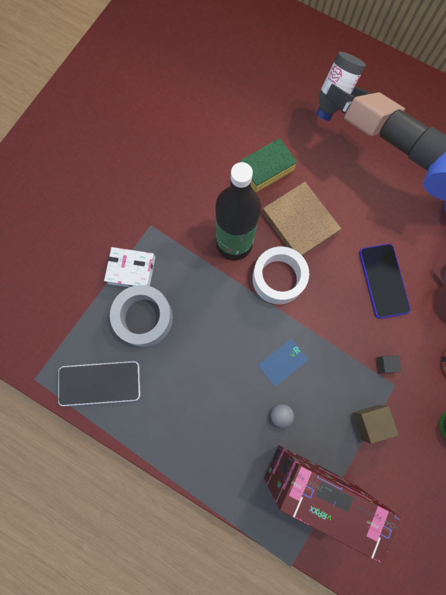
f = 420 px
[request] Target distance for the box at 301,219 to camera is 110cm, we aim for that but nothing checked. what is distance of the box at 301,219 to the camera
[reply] around 87.3cm
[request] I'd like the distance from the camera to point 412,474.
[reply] around 79.9cm
